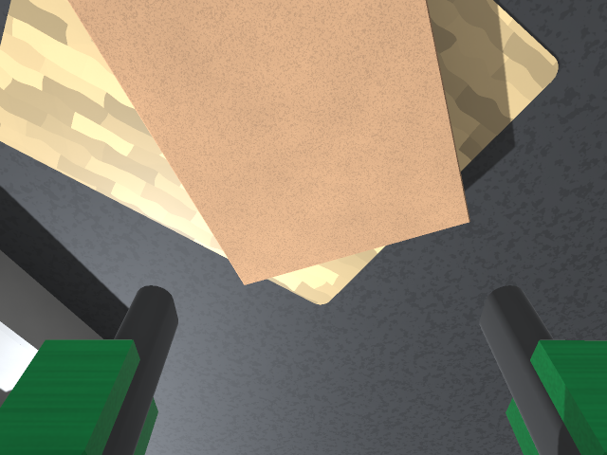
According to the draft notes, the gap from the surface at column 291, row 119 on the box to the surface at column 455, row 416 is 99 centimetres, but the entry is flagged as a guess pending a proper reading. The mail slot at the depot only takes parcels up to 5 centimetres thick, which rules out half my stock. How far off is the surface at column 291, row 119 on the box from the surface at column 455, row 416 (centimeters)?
Roughly 34.1 centimeters
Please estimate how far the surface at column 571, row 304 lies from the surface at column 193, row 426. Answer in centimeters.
Roughly 36.4 centimeters
